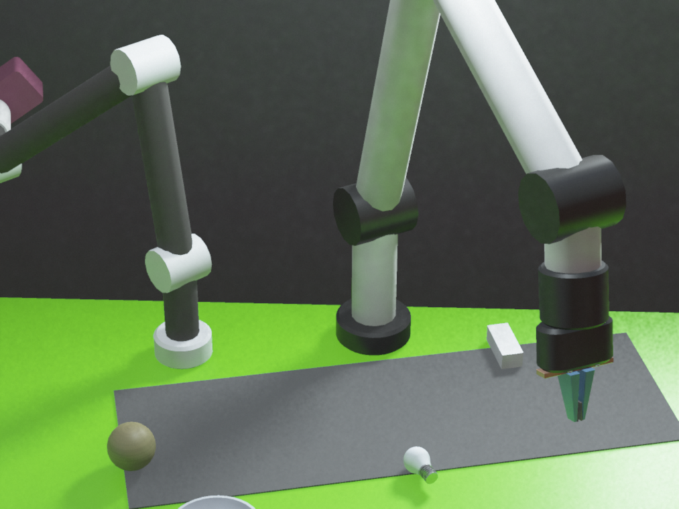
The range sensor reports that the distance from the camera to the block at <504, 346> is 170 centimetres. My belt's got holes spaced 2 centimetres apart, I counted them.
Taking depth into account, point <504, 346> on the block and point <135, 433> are 40 centimetres apart.
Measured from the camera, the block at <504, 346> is 170 centimetres away.
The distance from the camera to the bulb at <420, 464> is 154 centimetres.
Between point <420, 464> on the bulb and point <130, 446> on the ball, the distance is 27 centimetres.
